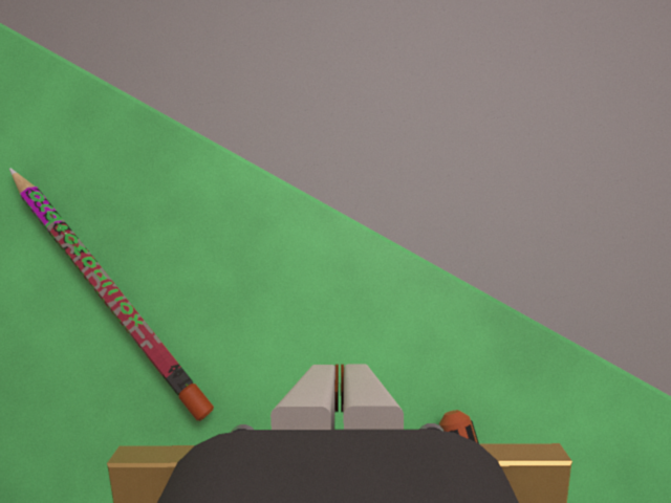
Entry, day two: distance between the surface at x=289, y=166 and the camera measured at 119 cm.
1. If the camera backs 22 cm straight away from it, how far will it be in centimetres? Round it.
141 cm
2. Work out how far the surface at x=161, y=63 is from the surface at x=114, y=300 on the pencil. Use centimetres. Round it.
Approximately 120 cm
